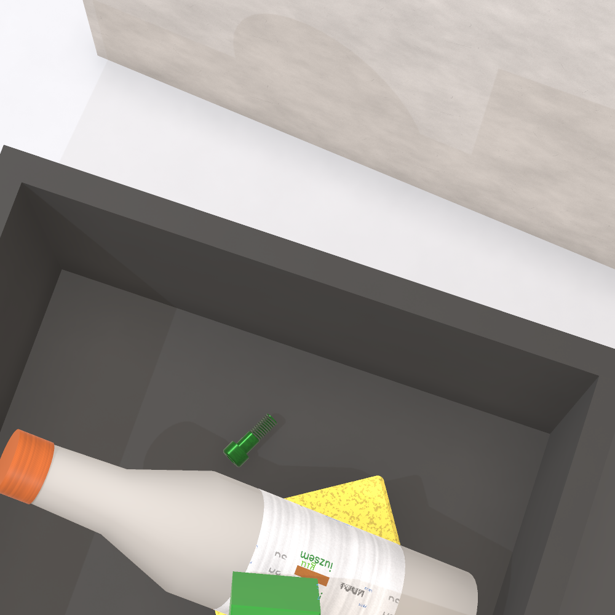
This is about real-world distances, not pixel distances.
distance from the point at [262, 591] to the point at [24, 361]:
23.4 centimeters
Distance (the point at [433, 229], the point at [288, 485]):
83.2 centimeters
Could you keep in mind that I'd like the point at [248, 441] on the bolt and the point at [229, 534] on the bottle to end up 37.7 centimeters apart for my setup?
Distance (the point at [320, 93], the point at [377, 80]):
10.3 centimeters
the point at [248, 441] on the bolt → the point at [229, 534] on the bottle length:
13.2 centimeters
